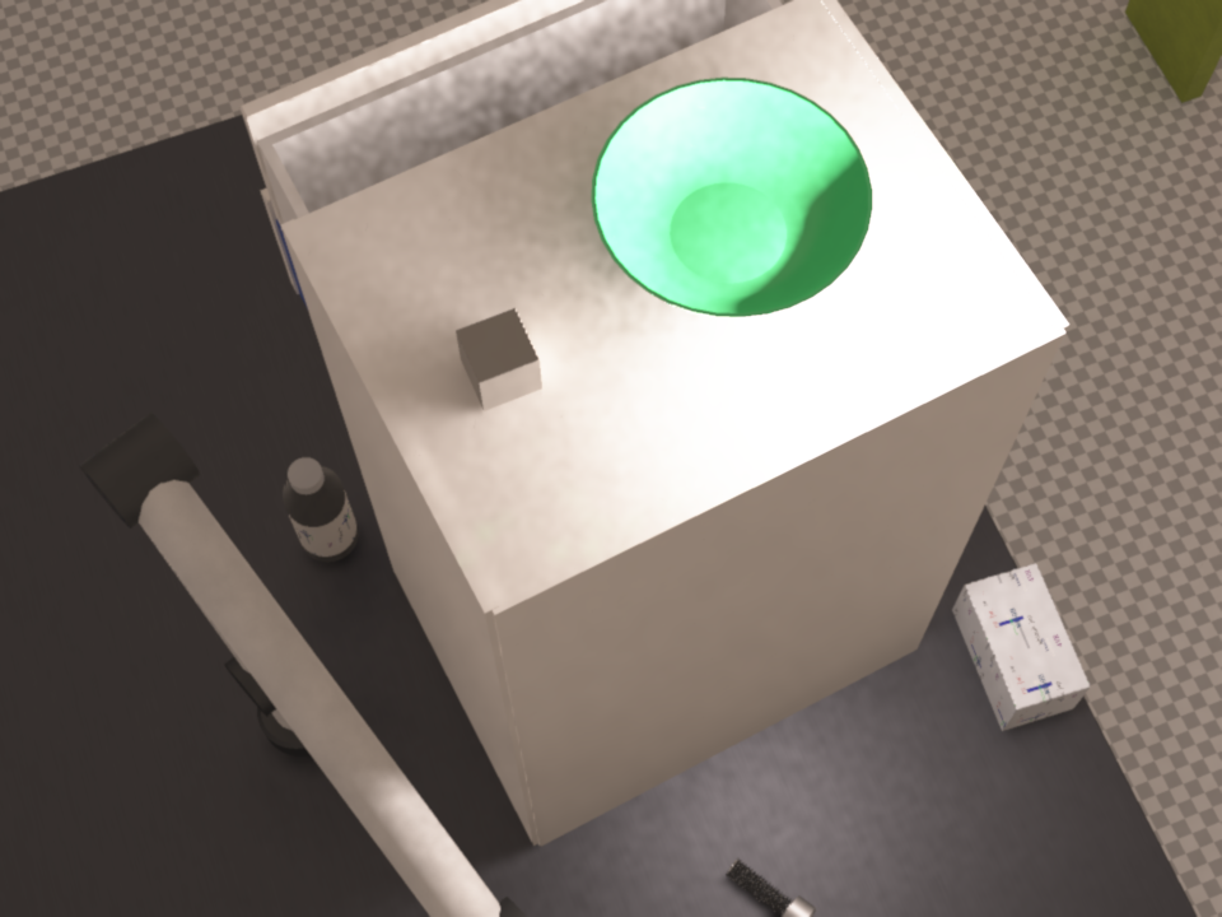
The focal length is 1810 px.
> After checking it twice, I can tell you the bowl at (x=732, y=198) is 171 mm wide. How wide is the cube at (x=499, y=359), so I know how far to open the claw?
41 mm.
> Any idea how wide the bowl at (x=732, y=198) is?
171 mm.
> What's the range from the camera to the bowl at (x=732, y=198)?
1149 mm.
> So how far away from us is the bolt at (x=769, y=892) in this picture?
1566 mm.
